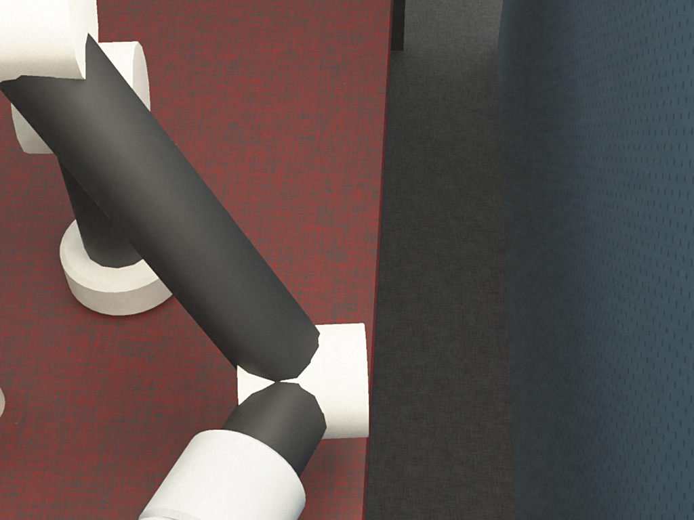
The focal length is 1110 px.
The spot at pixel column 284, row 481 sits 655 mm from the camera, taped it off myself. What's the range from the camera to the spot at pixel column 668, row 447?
Depth: 797 mm.

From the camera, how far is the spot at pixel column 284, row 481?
According to the information above, 655 mm.

